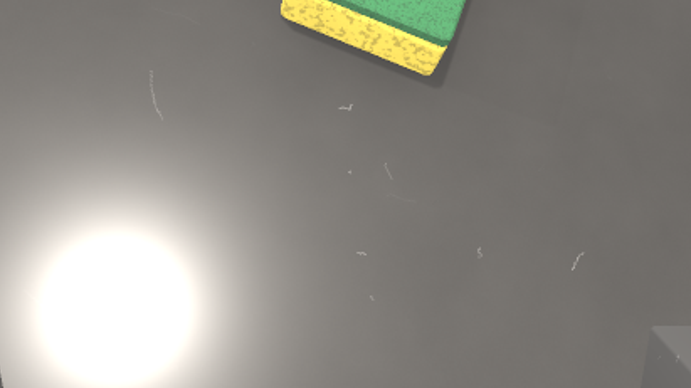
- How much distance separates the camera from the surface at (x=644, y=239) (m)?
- Approx. 0.26 meters
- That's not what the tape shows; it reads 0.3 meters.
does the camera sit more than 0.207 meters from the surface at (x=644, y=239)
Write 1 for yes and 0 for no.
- 1
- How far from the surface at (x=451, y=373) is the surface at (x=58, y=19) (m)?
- Approx. 0.225 meters
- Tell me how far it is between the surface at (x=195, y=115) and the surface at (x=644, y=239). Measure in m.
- Approx. 0.206 meters
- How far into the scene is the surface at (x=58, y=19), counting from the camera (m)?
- Approx. 0.284 meters
